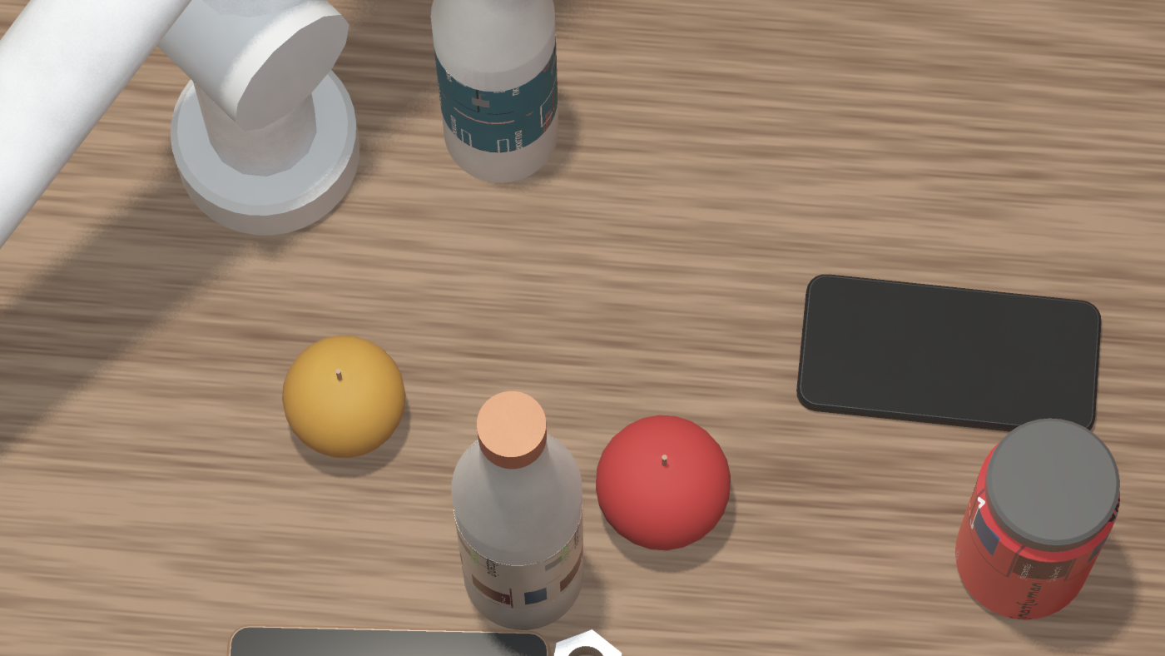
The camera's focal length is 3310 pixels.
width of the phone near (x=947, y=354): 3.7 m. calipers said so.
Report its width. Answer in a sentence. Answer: I think there's been a mix-up: it looks like 0.07 m, not 3.7 m.
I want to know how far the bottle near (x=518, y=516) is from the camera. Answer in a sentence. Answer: That's 1.48 m.
